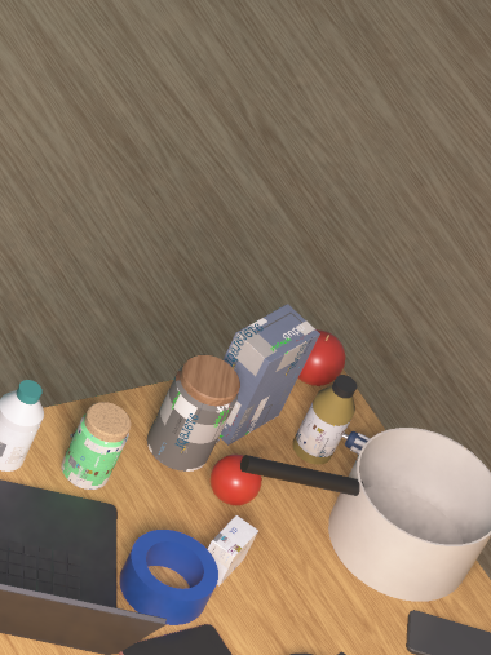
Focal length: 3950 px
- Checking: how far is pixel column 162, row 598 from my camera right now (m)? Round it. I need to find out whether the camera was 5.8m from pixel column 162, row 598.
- 4.9m
